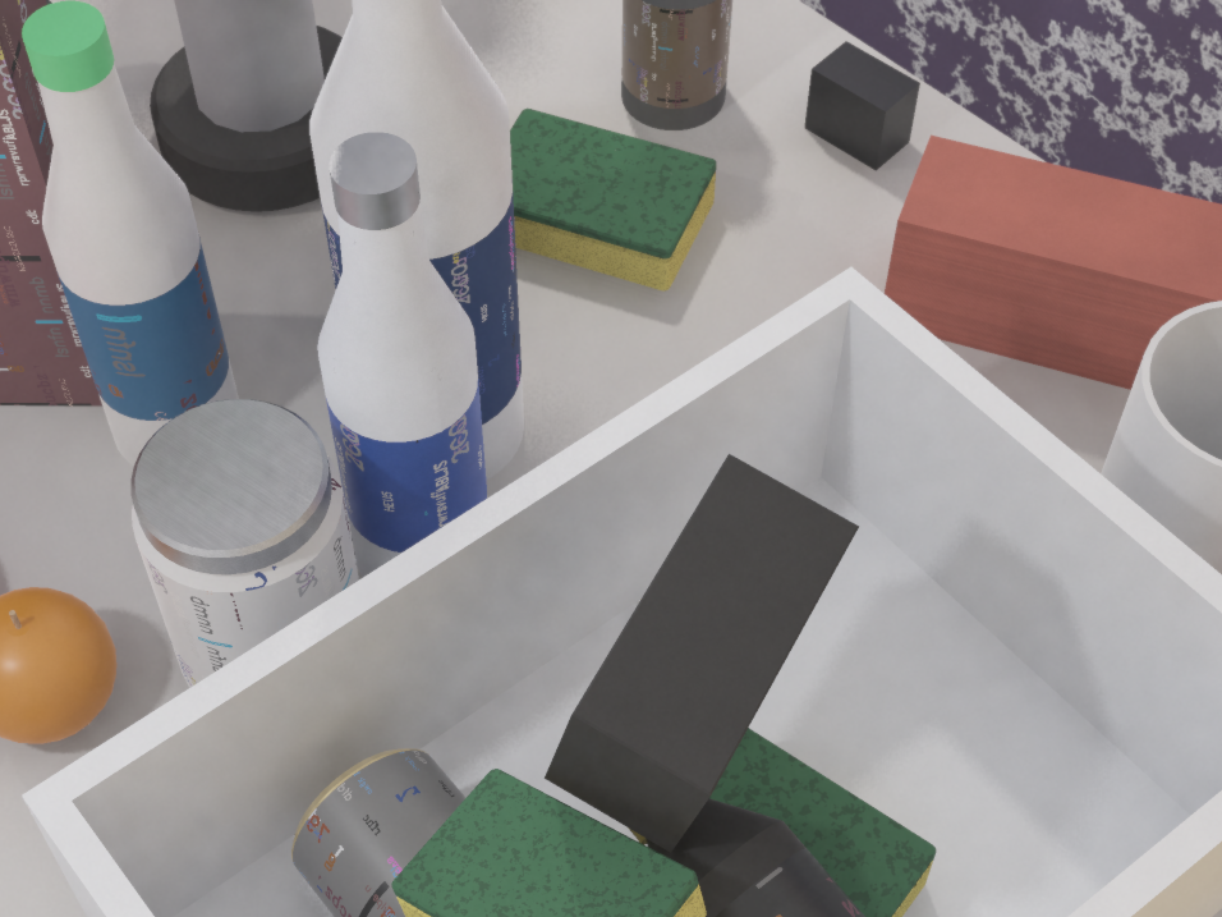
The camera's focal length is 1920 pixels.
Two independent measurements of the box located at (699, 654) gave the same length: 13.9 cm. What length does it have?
13.9 cm

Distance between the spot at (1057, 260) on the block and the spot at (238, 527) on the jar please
approx. 41.2 cm

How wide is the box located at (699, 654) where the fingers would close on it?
approx. 5.5 cm

